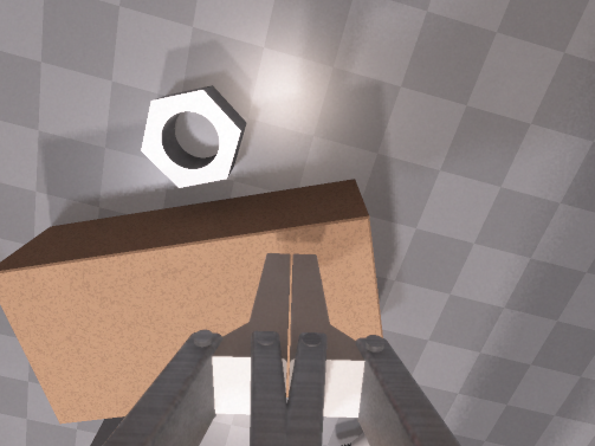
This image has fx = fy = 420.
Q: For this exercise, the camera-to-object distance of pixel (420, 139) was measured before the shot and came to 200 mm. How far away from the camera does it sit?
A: 200 mm
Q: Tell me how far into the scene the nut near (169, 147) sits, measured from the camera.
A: 190 mm
